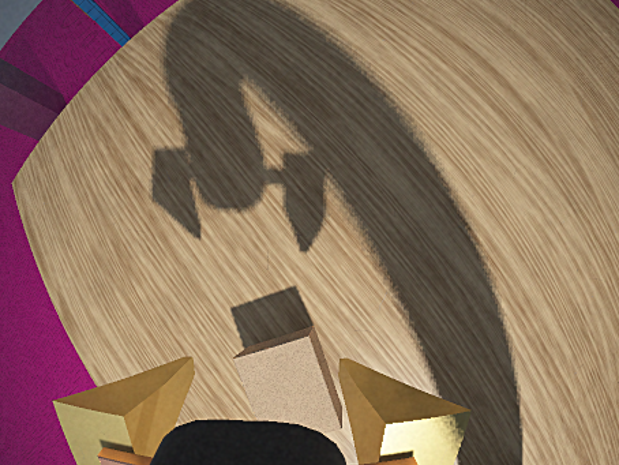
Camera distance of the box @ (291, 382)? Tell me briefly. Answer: It's roughly 20.8 centimetres from the lens.
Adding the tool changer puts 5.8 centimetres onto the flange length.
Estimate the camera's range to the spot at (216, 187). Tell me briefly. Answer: The depth is 28.2 centimetres.
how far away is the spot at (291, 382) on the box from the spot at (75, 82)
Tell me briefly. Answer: 238.3 centimetres
